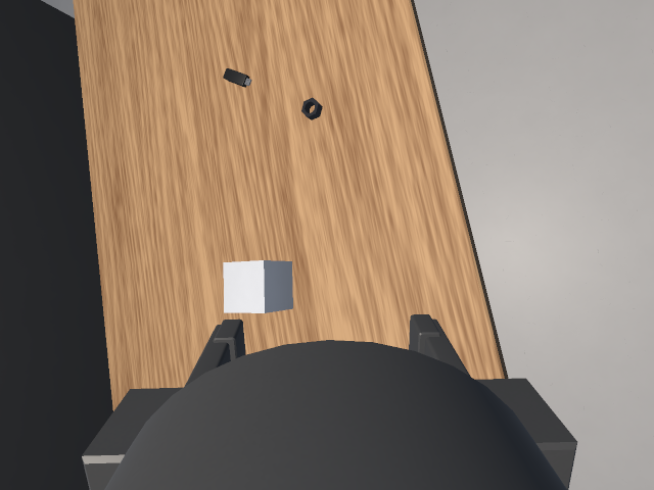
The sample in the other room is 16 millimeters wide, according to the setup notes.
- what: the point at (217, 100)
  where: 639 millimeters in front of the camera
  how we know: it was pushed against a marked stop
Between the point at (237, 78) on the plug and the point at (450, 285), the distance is 433 millimeters.
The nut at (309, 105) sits 552 millimeters from the camera.
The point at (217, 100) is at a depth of 639 millimeters.
